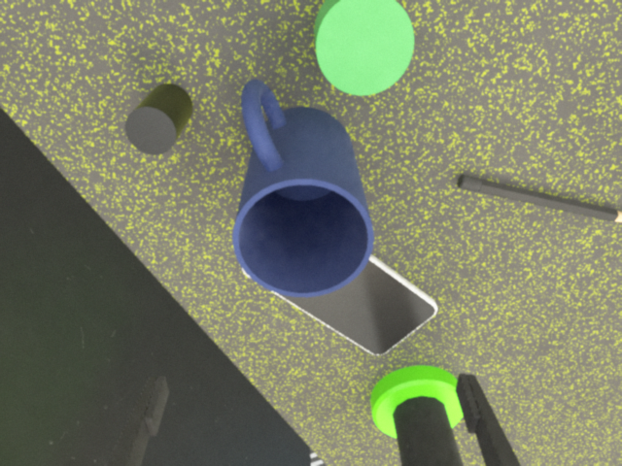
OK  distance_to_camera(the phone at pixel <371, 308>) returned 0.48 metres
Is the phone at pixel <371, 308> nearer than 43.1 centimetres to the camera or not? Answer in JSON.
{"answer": false}

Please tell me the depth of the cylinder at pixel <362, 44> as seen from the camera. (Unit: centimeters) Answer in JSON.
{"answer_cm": 30.2}

